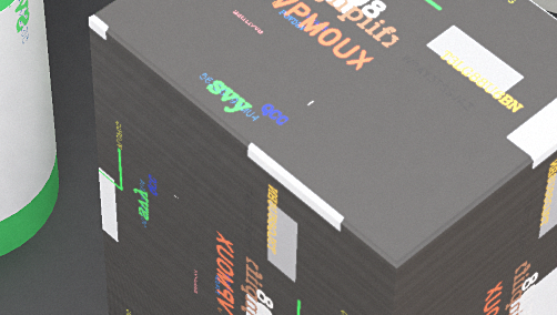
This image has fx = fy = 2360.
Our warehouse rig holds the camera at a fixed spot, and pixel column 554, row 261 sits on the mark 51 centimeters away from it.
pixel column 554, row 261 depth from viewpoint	51 centimeters
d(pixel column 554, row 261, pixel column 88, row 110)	23.4 centimeters
